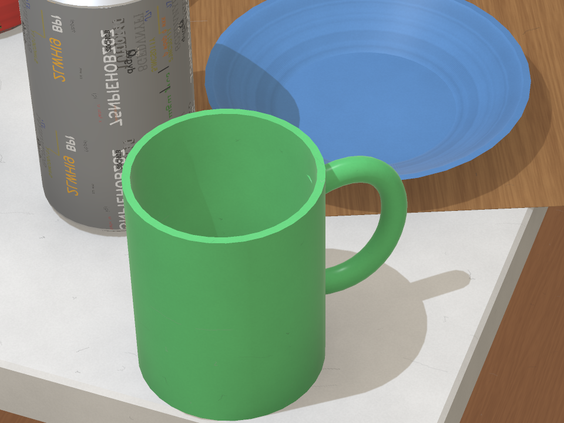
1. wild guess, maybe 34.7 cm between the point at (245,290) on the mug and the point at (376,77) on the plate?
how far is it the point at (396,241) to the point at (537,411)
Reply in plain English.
Just about 109.9 cm.
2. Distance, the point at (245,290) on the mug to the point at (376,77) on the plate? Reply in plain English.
21.5 cm
